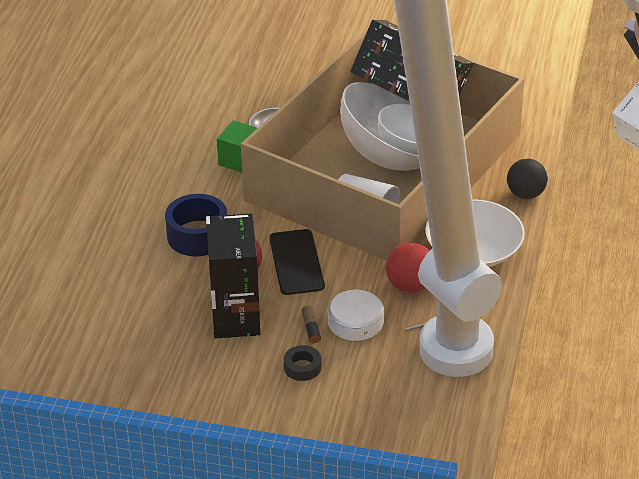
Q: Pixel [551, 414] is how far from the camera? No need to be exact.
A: 13 feet
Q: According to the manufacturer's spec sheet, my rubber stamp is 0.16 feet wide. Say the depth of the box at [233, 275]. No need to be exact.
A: 9 feet
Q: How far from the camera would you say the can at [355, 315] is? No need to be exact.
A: 9 feet
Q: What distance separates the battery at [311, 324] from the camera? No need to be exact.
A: 9 feet
